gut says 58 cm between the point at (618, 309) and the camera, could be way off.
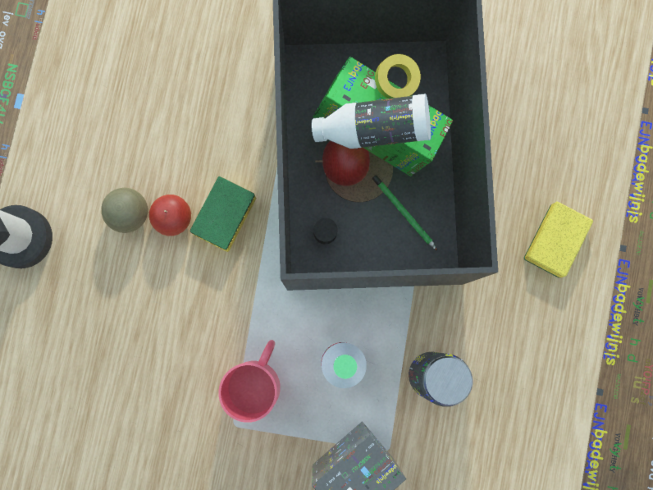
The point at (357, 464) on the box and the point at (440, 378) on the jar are 15 cm apart.
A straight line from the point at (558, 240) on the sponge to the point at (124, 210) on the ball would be 62.2 cm long.
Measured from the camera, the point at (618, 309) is 197.6 cm away.
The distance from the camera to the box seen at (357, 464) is 95 cm.
